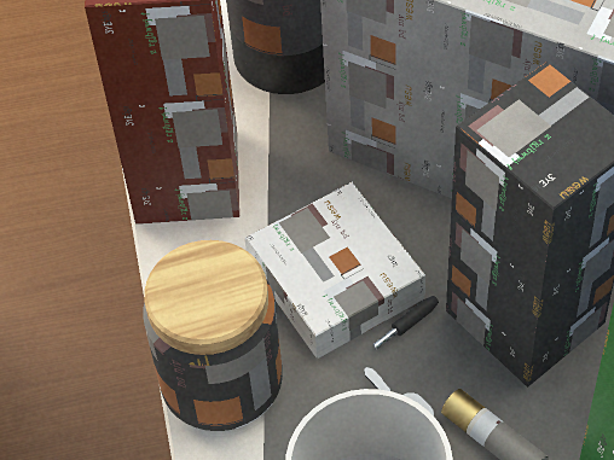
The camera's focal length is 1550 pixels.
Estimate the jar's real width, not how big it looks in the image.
70 mm
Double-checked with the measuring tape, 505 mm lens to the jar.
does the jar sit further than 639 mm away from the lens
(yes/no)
No
